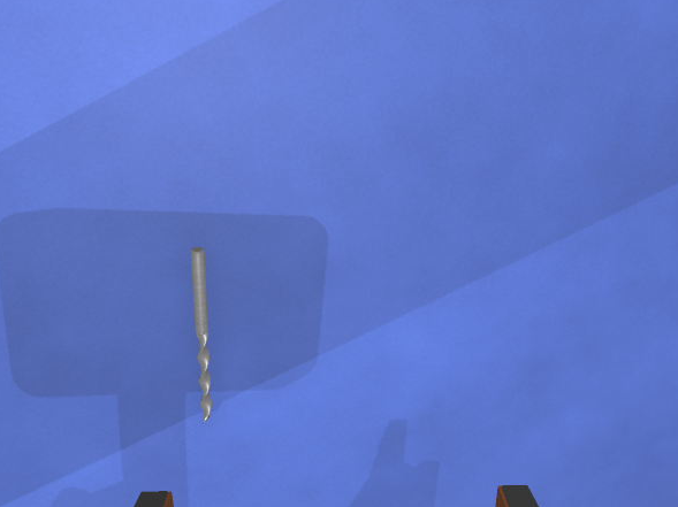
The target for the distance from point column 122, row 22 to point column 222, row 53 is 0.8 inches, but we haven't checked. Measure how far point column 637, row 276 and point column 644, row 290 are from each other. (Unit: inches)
Roughly 0.3 inches
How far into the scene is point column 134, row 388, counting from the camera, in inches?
Roughly 6.8 inches
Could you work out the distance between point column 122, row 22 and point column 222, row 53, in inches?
Roughly 0.9 inches
